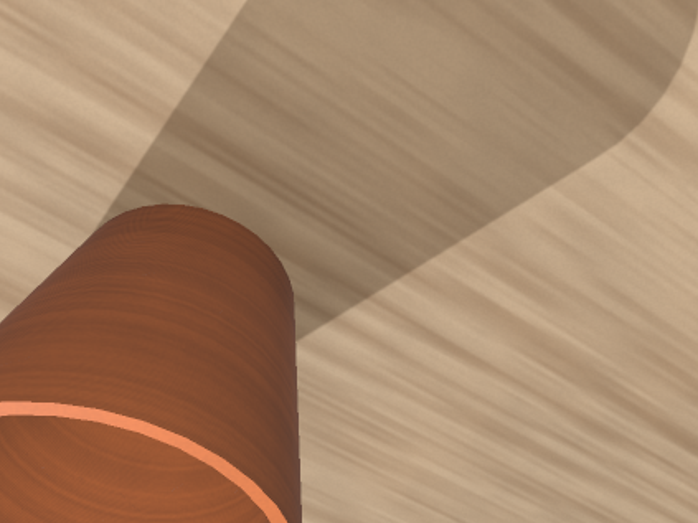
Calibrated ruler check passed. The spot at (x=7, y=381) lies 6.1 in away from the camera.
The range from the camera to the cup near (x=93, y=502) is 8.9 in.
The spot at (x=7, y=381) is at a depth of 6.1 in.
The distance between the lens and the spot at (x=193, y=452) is 6 in.
